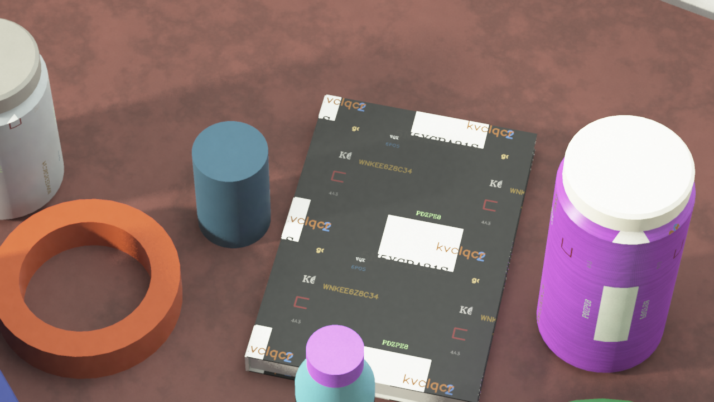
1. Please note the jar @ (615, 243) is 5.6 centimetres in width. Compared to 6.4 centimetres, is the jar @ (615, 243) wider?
No.
